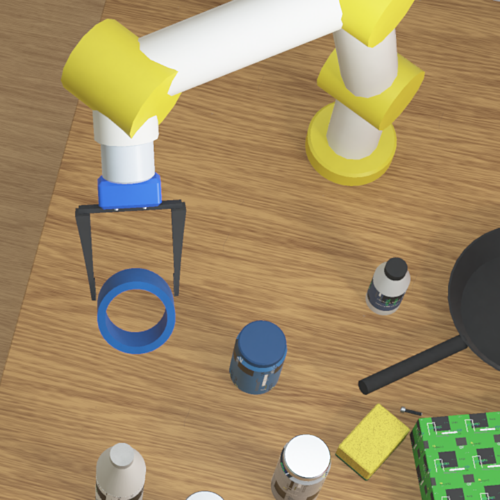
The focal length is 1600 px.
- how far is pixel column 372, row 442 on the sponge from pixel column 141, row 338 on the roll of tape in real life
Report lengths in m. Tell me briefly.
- ~0.39 m
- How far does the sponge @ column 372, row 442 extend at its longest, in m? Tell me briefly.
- Looks like 0.09 m.
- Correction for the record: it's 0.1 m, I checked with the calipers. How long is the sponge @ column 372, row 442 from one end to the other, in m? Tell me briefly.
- 0.1 m end to end.
